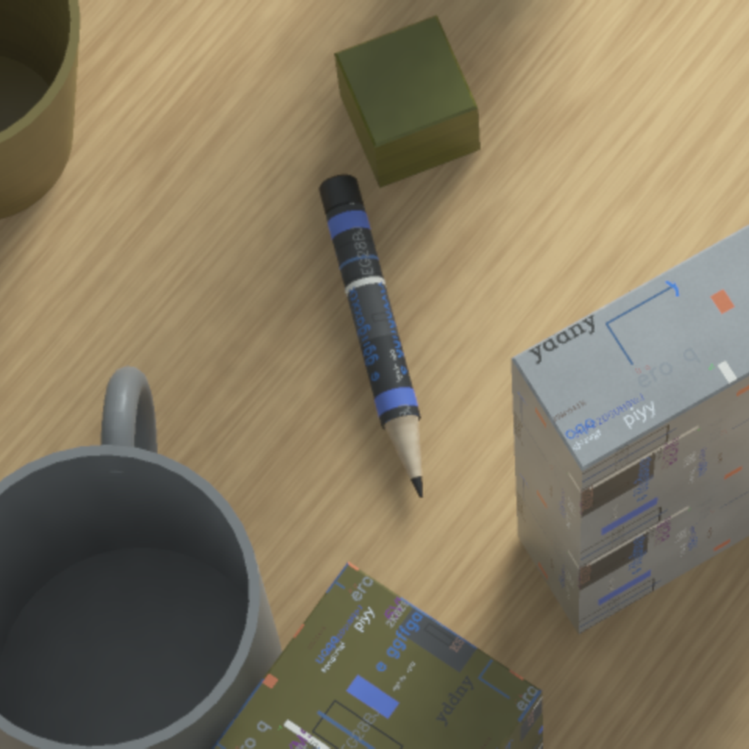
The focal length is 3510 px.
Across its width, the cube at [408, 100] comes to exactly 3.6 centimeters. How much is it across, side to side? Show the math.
Physical span ≈ 3.6 cm (given)
So the width is 3.6 cm.
